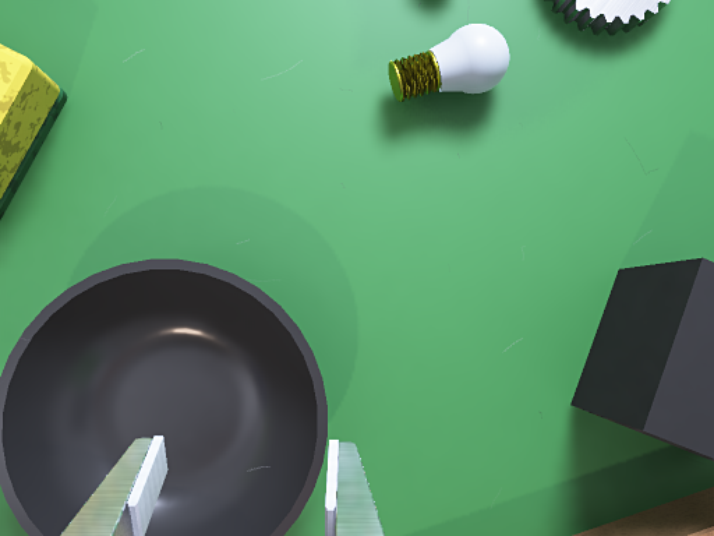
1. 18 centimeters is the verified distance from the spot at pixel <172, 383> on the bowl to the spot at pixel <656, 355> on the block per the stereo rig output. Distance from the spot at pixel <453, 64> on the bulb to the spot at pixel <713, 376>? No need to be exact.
approximately 15 centimeters
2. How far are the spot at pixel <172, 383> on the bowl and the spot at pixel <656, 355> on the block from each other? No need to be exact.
18 centimeters
